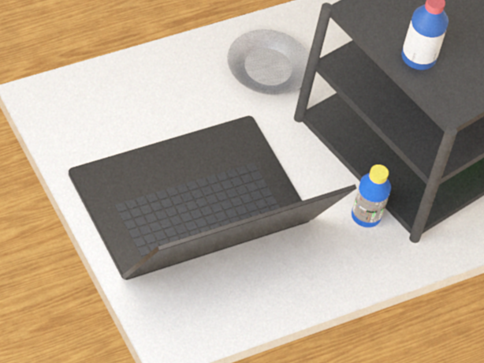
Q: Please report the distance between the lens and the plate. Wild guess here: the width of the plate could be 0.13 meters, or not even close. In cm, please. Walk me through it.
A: Real span ~ 14.1 cm
Edge pixels: (227, 51), (304, 70)
Span in the image = sqrt((304 - 227)**2 + (70 - 51)**2) = 79 px
Focal length ~ 2220 px
Depth = focal length * real span / span in the image = 2220 * 14.1 / 79 = 396.2 cm
